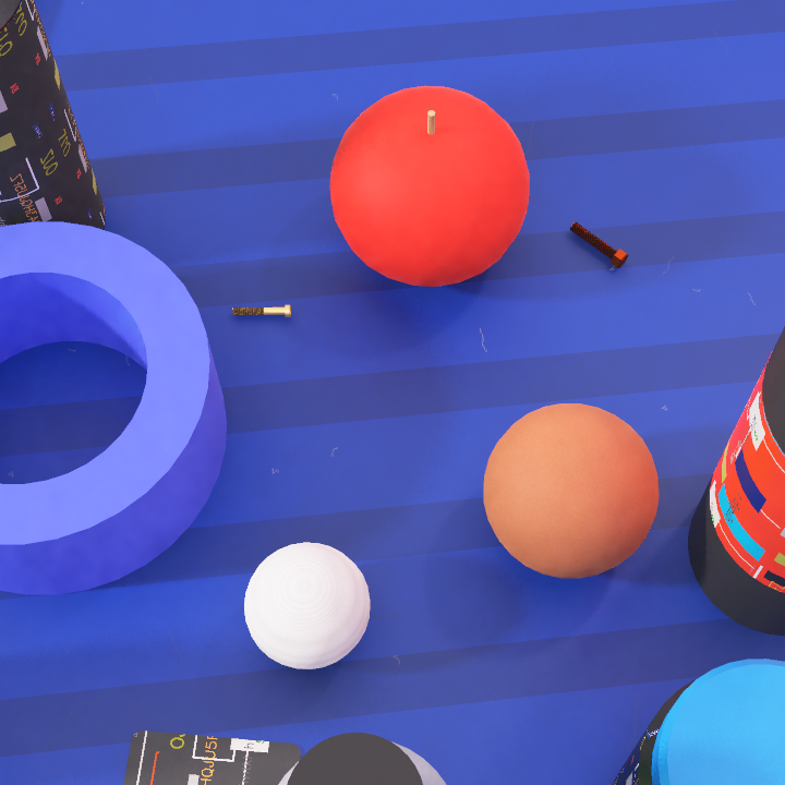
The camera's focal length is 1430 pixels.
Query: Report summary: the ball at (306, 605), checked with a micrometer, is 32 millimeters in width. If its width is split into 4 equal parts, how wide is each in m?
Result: 0.008 m
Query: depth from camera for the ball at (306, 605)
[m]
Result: approx. 0.36 m
